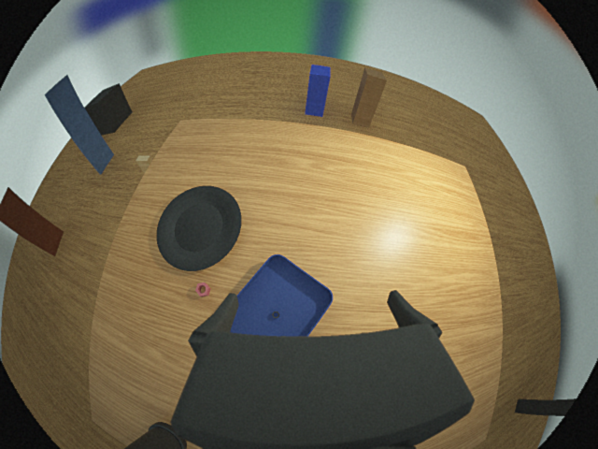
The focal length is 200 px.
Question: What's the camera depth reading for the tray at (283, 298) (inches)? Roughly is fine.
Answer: approx. 15 inches

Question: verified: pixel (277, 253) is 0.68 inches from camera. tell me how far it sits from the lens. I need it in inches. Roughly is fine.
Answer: Roughly 16 inches. The 0.68 inches figure must have the wrong number or unit.

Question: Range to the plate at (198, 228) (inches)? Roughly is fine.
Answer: approx. 17 inches

